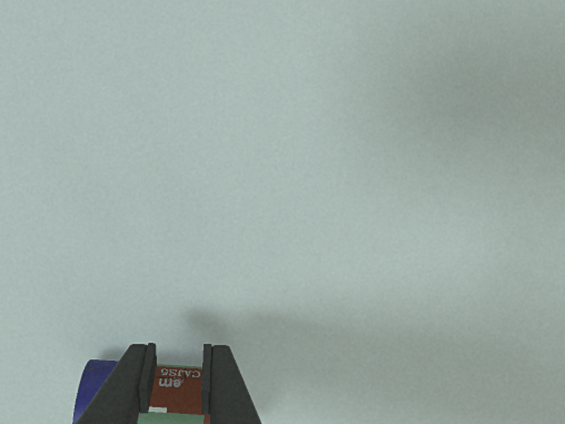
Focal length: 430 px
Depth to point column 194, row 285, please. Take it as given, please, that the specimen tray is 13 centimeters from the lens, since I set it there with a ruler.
~13.8 centimeters
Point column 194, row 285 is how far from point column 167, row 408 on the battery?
~3.7 centimeters
